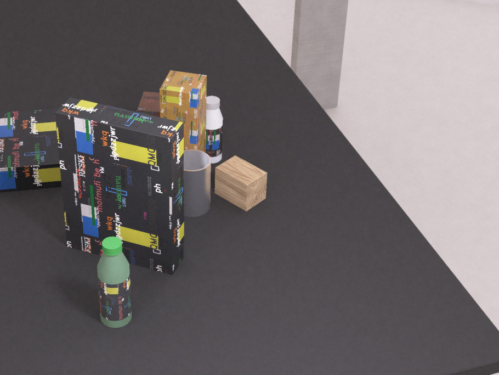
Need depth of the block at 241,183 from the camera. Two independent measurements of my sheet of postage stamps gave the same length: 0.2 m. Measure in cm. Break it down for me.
Actual size ≈ 10.8 cm
Edges: (215, 168), (265, 197)
Apparent size = √((265 − 215)² + (197 − 168)²) = 58 px
Focal length ≈ 990 px
Depth = focal length × actual size ÷ apparent size = 990 × 10.8 ÷ 58 = 184.3 cm
